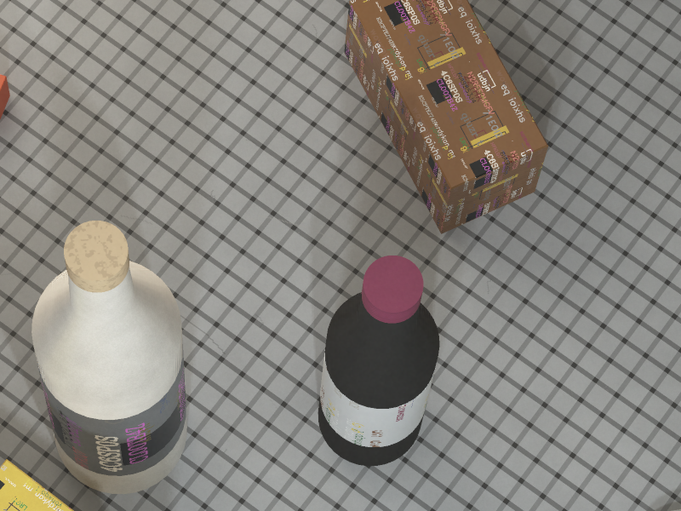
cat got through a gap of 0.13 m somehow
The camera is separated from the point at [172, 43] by 1.59 m.
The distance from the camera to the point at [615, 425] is 1.52 m.
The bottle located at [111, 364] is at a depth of 1.3 m.
